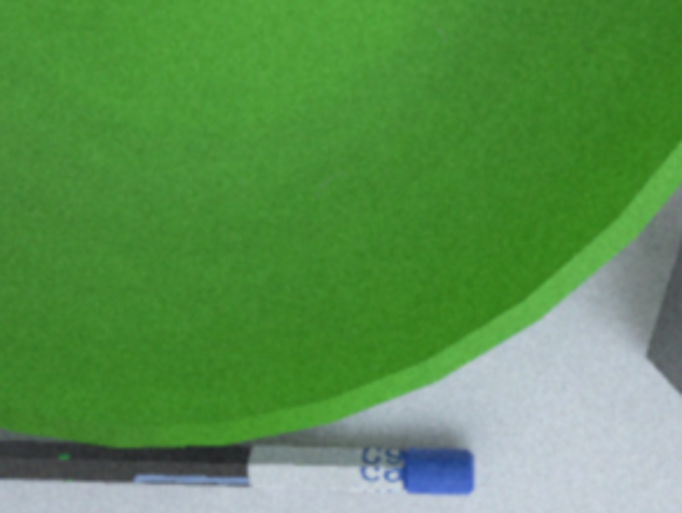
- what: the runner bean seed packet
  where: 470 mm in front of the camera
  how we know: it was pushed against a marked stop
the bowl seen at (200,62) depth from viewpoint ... 124 mm
